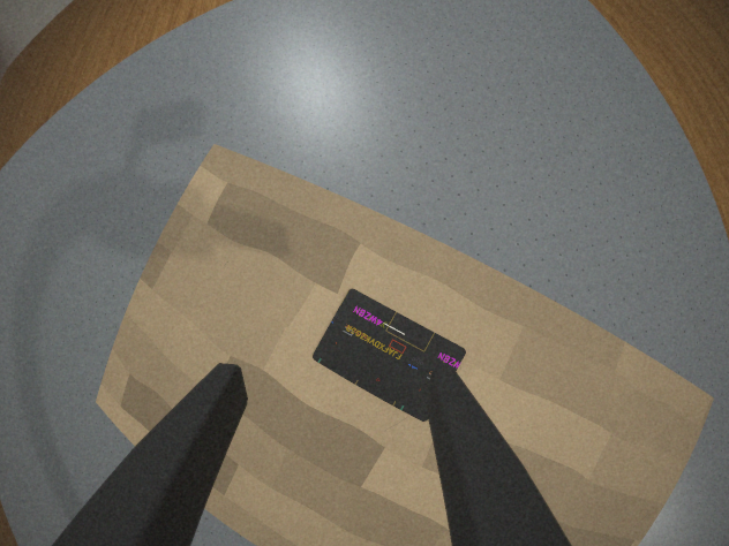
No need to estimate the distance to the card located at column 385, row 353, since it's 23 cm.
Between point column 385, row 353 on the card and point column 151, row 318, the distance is 21 cm.
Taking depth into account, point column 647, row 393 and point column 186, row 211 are 44 cm apart.
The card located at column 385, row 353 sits 23 cm from the camera.
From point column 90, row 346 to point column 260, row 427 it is 23 cm.
